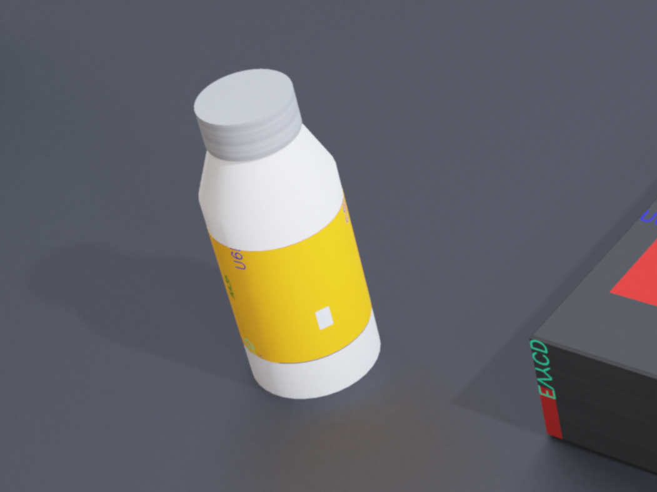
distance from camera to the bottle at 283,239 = 52.5 centimeters
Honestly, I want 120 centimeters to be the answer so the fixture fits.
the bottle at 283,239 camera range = 52.5 centimeters
